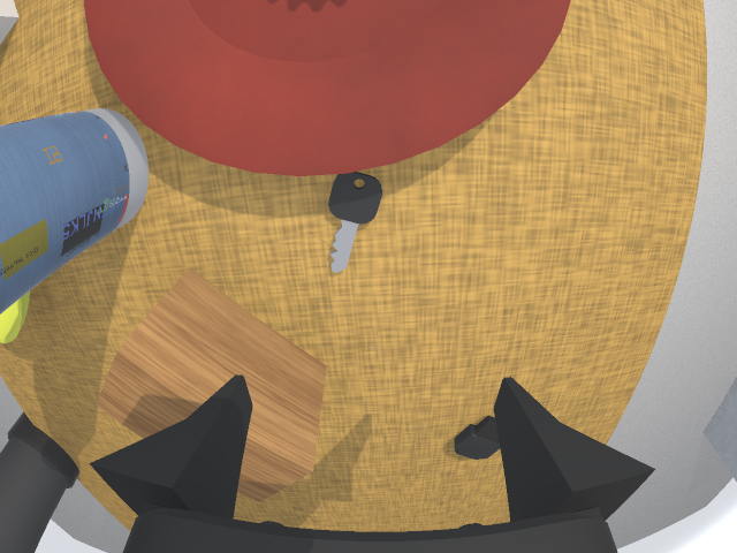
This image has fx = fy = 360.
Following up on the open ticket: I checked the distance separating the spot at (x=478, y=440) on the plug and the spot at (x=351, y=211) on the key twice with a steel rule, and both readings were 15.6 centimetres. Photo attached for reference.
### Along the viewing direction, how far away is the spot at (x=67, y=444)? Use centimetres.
24.1

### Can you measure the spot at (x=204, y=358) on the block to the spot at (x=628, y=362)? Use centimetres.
24

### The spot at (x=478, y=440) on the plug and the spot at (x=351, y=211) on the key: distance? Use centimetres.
15.6

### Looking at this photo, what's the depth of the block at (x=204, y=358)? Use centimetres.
12.8

